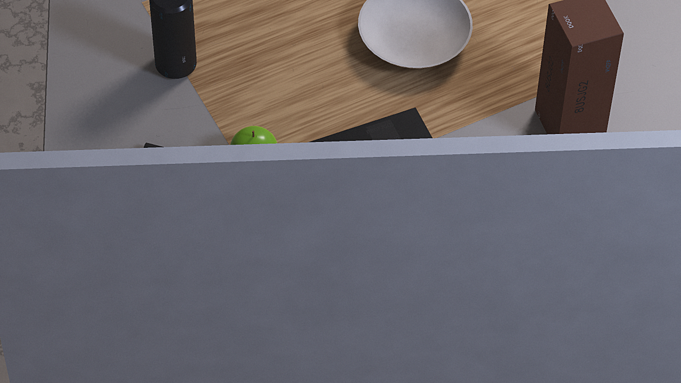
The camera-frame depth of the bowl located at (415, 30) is 2.84 m.
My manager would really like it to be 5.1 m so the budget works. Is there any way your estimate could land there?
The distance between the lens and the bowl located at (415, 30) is 2.84 m.
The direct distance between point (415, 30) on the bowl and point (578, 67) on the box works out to 0.31 m.
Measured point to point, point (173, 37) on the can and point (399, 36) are 0.3 m apart.
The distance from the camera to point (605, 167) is 2.11 m.
